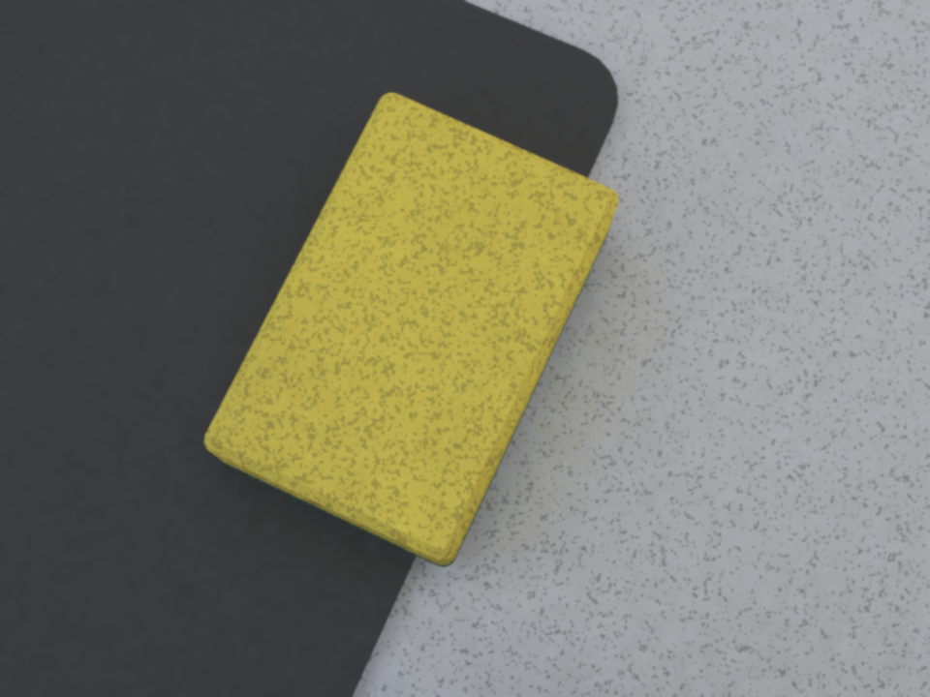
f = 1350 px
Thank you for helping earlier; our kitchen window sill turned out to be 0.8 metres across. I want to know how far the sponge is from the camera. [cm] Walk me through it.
True size ≈ 5.6 cm
Edges: (293, 267), (537, 383)
Size in pixels = √((537 - 293)² + (383 - 267)²) = 270 px
Distance = focal length · true size / size in pixels = 1350 · 5.6 / 270 = 28.0 cm
